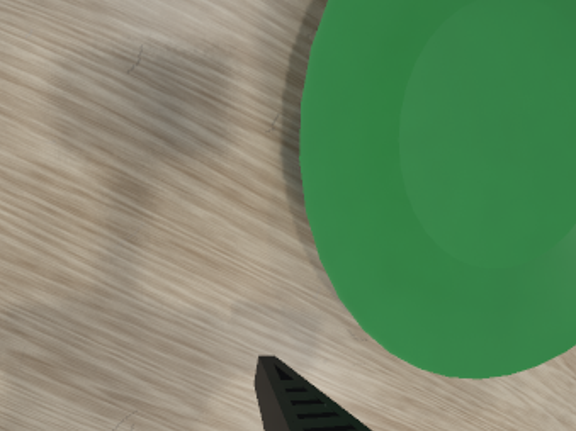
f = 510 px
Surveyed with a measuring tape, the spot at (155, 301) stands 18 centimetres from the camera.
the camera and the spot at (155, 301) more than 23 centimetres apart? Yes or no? no
